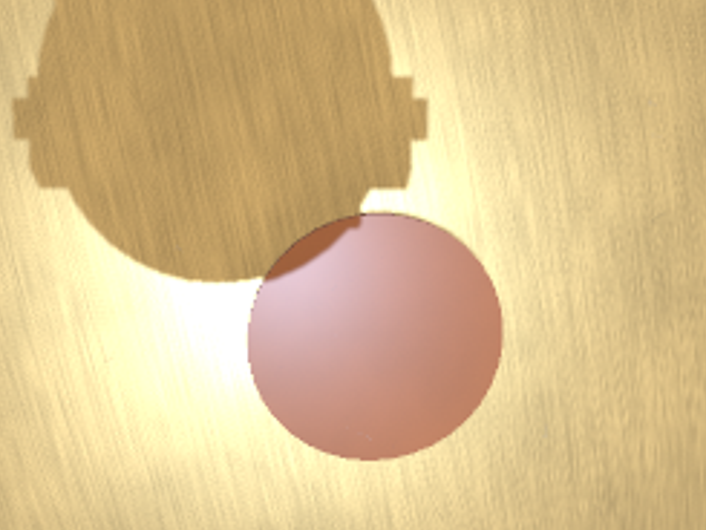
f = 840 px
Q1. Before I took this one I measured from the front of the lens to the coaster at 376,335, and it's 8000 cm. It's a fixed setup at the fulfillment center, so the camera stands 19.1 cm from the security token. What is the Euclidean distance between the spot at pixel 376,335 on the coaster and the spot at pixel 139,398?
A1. 8.9 cm

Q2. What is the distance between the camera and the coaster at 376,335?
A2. That 8000 cm doesn't fit this picture. I'd estimate 29.6 cm.

